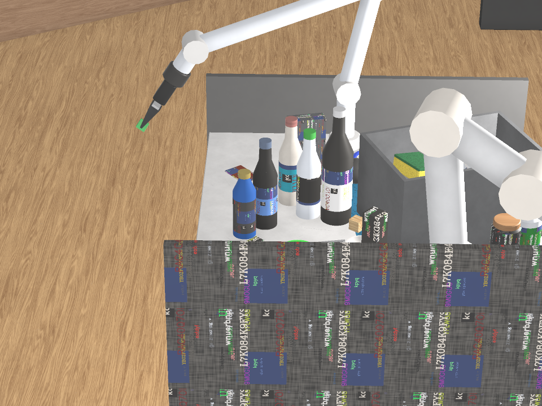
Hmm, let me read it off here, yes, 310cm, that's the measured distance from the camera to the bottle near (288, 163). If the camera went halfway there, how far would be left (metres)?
1.55
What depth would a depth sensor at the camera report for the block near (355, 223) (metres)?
3.05
